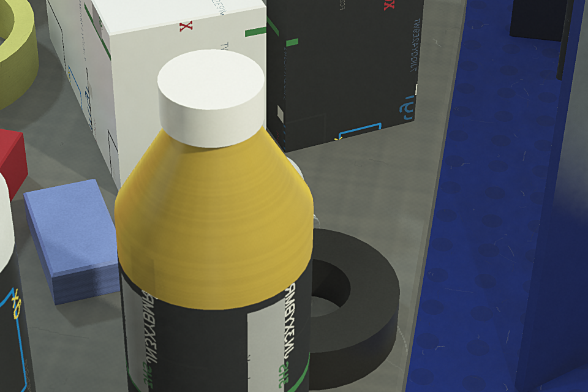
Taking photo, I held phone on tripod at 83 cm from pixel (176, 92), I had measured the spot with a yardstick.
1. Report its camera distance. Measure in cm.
83 cm
